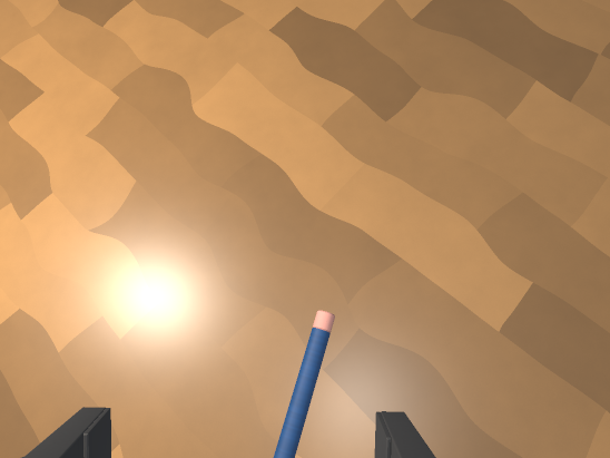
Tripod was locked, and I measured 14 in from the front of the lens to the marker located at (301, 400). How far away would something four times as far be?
56 in
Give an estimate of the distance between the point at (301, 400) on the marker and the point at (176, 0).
19.3 in
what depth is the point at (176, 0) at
22 in
